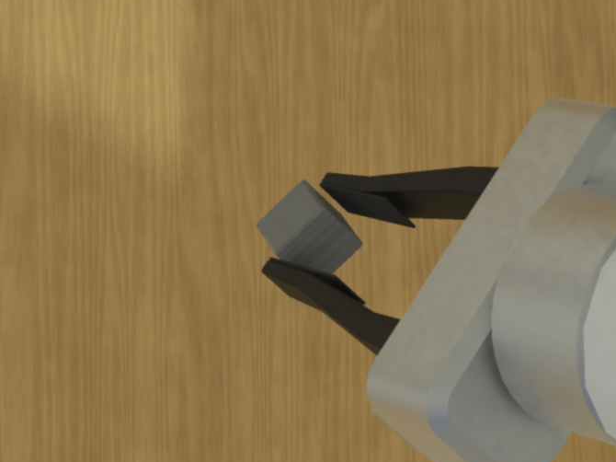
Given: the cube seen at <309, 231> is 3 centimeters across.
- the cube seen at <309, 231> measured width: 3 centimeters
